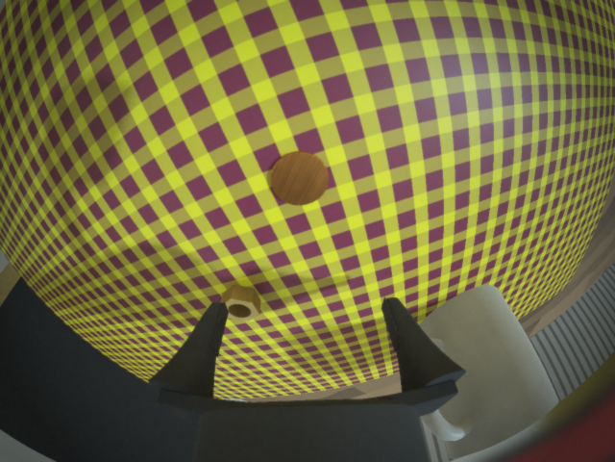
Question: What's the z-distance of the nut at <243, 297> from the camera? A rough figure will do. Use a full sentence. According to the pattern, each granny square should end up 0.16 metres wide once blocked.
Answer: The distance between the lens and the nut at <243, 297> is 0.12 metres.

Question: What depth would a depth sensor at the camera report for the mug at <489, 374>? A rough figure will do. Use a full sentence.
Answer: The distance from the camera to the mug at <489, 374> is 0.1 metres.

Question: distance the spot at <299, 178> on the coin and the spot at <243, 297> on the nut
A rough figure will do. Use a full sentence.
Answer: The straight-line distance between the spot at <299, 178> on the coin and the spot at <243, 297> on the nut is 0.07 metres.

